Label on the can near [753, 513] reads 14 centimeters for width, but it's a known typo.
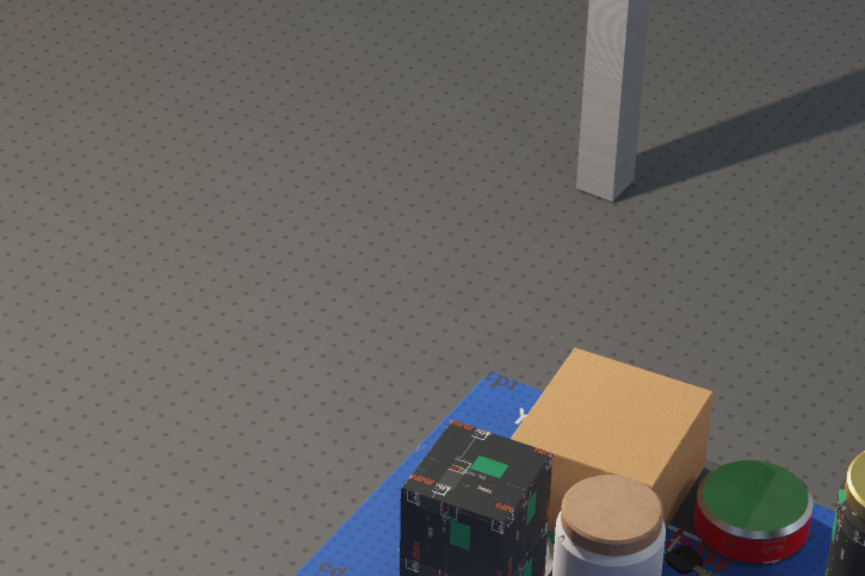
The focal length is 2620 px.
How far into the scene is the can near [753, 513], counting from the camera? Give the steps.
Actual size ≈ 8.5 cm
Endpoints: (694, 513), (811, 513)
Size in the image = 811 − 694 = 117 px
Depth = focal length × actual size ÷ size in the image = 2620 × 8.5 ÷ 117 = 190.3 cm
